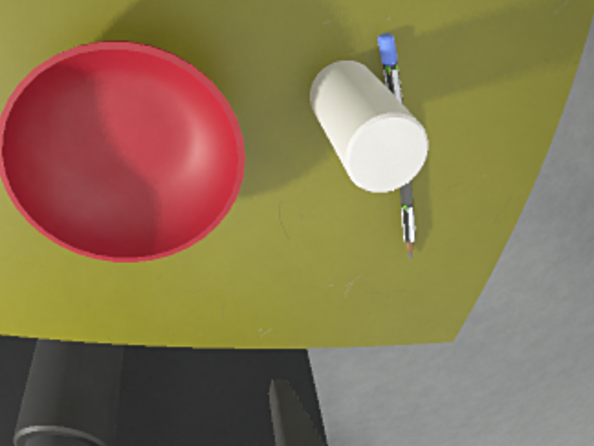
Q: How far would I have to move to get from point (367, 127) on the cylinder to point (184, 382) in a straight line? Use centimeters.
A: about 61.8 cm
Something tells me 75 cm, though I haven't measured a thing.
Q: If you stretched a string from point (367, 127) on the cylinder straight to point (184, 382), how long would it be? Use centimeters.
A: about 61.8 cm
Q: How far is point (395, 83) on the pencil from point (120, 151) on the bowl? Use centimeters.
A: about 13.8 cm
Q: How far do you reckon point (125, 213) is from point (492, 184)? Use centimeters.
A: about 21.6 cm
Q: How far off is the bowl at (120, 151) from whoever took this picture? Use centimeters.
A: about 22.9 cm
